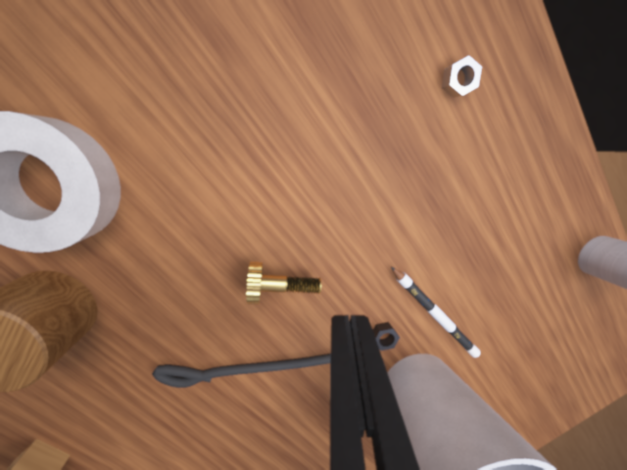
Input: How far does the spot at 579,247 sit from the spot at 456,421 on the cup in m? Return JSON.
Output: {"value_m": 0.15}
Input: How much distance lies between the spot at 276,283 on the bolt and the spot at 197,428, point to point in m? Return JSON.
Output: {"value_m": 0.14}
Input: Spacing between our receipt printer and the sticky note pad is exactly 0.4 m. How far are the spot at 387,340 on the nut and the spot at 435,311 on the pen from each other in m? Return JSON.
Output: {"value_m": 0.04}
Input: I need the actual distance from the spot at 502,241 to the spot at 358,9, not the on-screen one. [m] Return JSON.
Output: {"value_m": 0.16}
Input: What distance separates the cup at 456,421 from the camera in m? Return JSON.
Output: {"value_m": 0.15}
